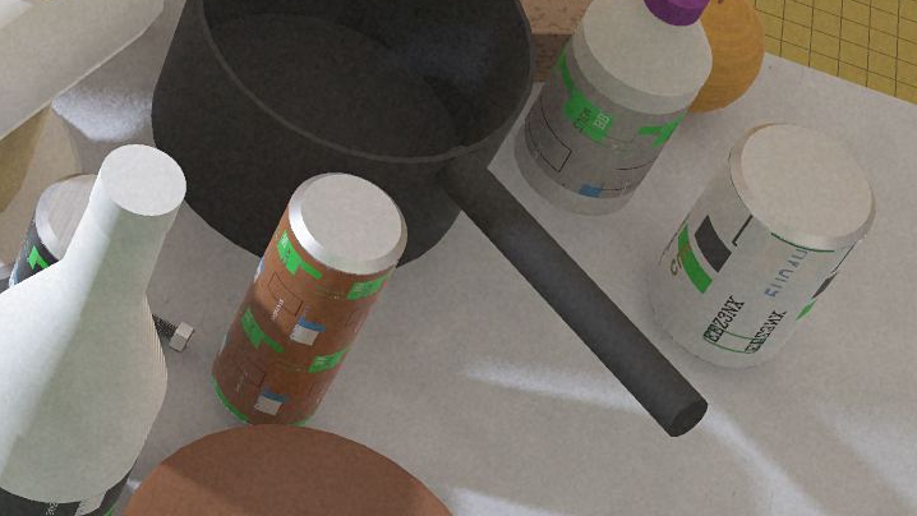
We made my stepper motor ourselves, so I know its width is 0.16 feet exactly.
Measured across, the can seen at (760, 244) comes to 0.2 feet.
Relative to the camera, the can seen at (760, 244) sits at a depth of 4.1 feet.
